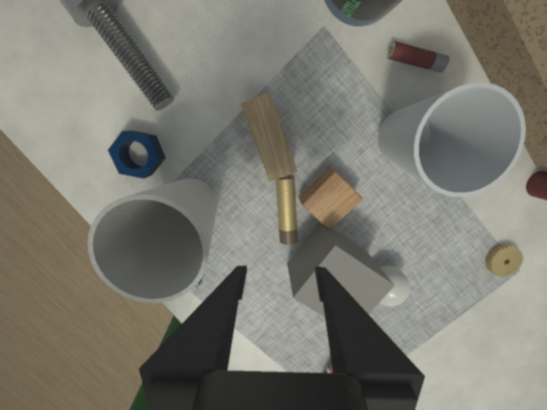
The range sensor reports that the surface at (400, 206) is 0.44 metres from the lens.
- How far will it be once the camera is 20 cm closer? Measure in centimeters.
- 24 cm
